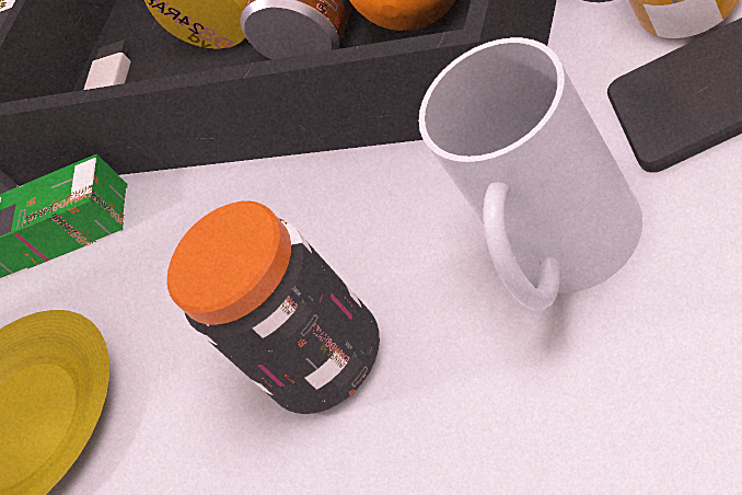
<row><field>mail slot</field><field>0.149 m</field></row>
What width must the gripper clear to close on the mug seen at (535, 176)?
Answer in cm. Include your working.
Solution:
Distance from the camera ≈ 58.2 cm
Edge pixels: (469, 203), (598, 131)
Apparent size = √((598 − 469)² + (203 − 131)²) = 148 px
Focal length ≈ 1240 px
Actual size = distance from the camera × apparent size ÷ focal length = 58.2 × 148 ÷ 1240 = 6.9 cm
